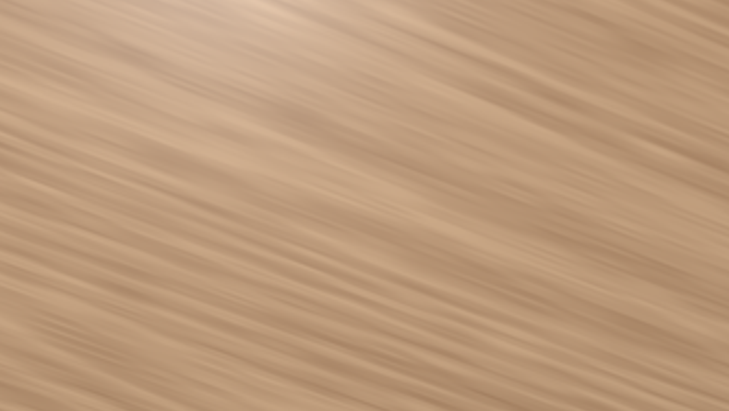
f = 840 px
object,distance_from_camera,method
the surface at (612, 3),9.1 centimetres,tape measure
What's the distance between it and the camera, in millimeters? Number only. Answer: 91
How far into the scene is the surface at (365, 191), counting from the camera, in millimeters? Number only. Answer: 98
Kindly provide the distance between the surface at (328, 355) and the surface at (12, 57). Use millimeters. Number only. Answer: 50
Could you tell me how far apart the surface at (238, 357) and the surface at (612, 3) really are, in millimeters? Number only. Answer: 60
